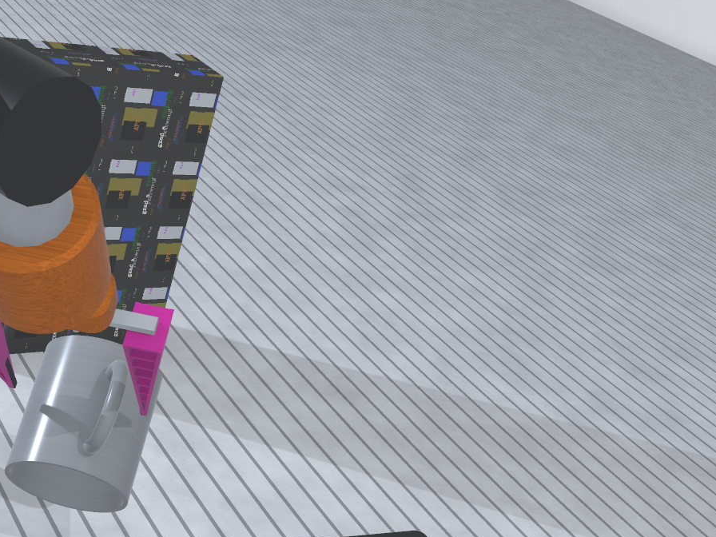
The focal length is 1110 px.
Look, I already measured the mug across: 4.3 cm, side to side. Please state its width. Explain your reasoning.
Physical size = 4.3 cm (your figure)
Answer: 4.3 cm
